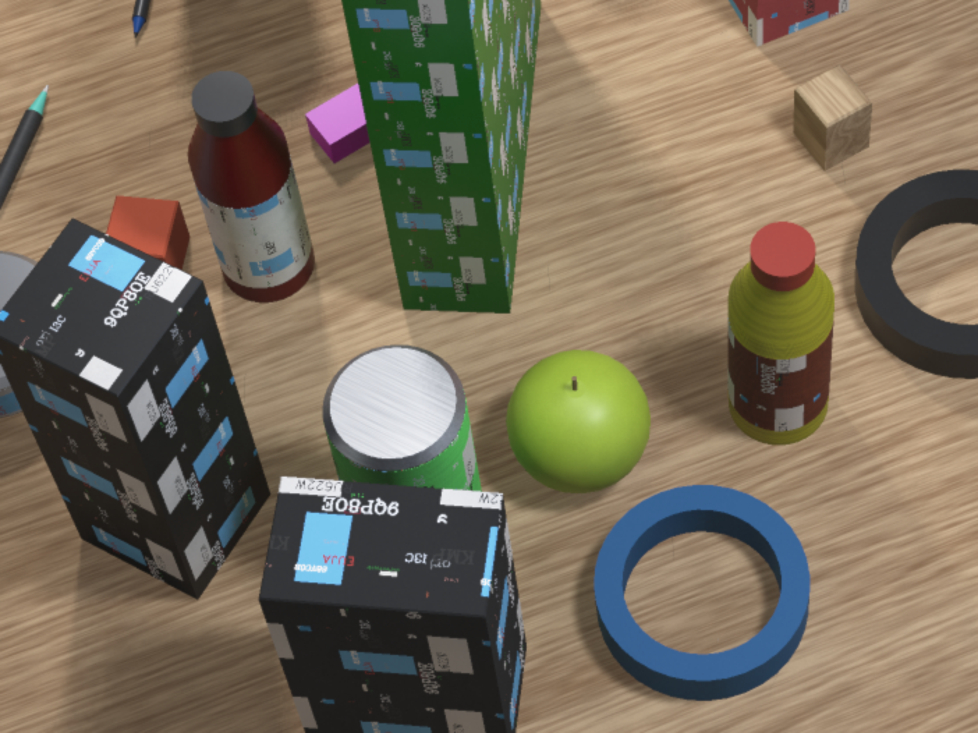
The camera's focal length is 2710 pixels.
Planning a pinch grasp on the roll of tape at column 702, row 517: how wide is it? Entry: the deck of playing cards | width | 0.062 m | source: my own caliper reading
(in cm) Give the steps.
Distance ~ 128.8 cm
Edges: (595, 592), (808, 592)
Span in the image = 808 - 595 = 213 px
True span = distance * span in the image / focal length = 128.8 * 213 / 2710 = 10.1 cm
